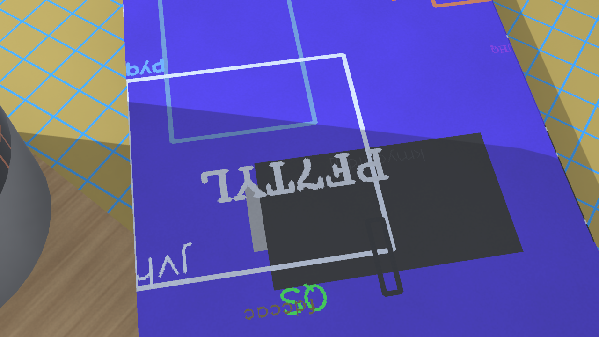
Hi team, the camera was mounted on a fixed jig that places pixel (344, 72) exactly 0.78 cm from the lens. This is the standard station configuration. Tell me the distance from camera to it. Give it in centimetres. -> 0.78 cm can't be right. It looks like about 23.3 cm.
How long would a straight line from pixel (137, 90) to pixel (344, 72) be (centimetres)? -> 7.3 cm.
